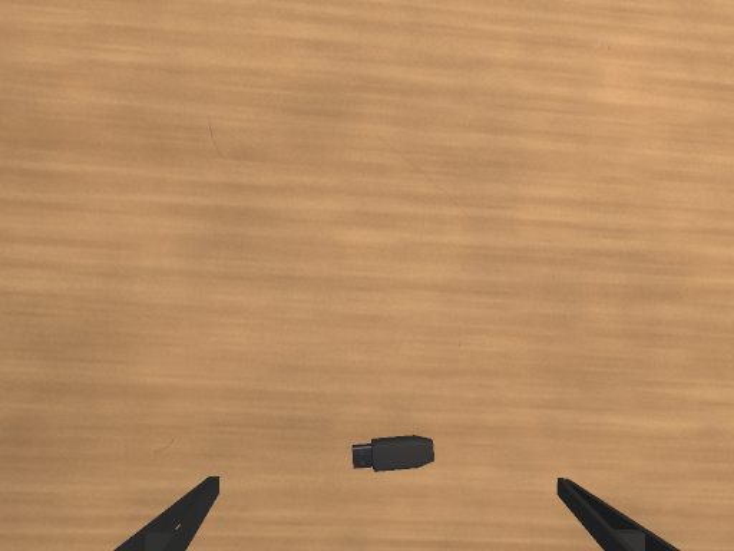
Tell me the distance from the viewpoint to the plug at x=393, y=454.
Estimated at 5.9 inches.
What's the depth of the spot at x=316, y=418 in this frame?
About 6.1 inches.
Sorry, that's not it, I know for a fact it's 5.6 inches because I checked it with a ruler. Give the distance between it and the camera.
5.6 inches, going by the figure you gave.
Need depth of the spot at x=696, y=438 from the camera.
The depth is 5.9 inches.
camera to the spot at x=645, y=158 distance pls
The depth is 5.9 inches.
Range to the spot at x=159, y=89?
It's 5.5 inches away.
